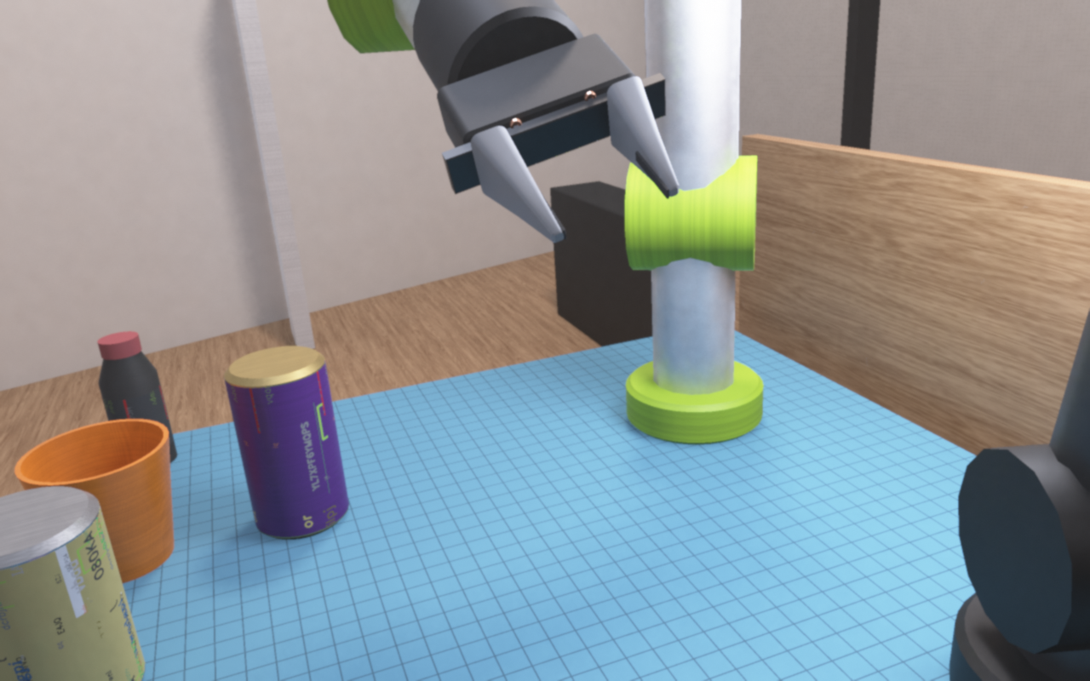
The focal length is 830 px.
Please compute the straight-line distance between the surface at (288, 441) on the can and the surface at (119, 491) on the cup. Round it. 10 cm
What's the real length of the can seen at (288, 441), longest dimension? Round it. 13 cm
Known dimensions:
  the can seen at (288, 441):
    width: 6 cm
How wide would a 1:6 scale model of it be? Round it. 1 cm
